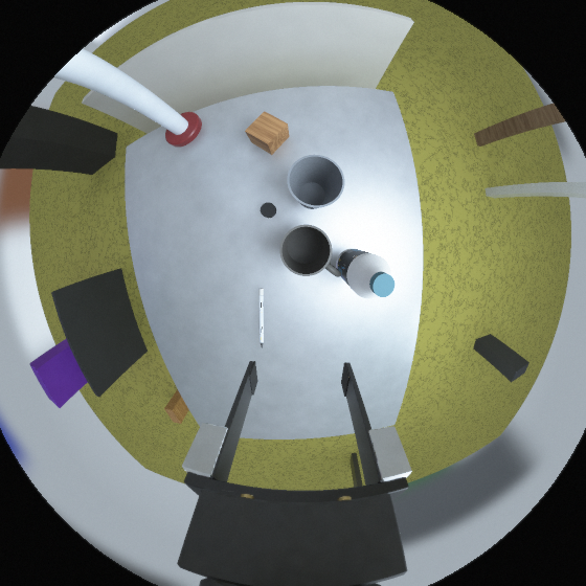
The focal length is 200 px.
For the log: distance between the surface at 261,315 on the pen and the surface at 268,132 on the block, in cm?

35.4 cm

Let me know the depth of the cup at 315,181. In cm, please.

32.9 cm

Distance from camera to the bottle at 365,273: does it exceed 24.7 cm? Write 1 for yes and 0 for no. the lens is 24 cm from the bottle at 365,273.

0

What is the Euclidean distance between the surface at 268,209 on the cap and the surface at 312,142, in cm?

15.9 cm

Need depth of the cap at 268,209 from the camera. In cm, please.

32.6 cm

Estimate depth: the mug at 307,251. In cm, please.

35.8 cm

